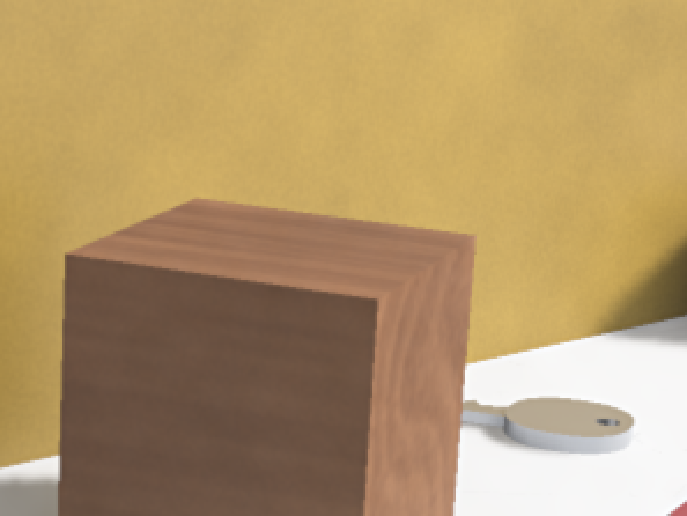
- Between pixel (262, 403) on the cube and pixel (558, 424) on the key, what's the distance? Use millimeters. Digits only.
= 91
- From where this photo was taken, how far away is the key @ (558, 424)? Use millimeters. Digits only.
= 348
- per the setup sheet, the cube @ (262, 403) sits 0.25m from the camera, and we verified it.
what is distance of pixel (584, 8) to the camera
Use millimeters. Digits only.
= 364
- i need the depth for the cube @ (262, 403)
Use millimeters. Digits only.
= 250
